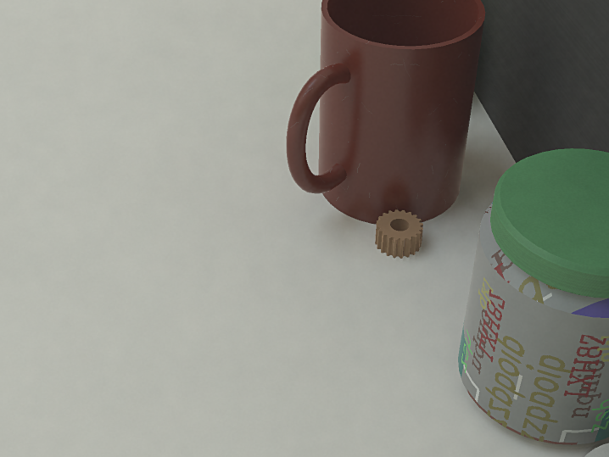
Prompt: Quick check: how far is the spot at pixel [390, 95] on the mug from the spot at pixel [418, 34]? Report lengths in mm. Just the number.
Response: 79

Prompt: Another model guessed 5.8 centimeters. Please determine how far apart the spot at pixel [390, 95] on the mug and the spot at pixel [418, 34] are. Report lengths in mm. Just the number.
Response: 79

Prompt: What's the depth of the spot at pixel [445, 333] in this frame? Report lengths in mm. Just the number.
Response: 444

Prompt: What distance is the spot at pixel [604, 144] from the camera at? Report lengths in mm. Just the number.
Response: 433

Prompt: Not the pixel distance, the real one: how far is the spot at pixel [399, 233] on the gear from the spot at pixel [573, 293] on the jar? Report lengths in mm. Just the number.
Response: 150

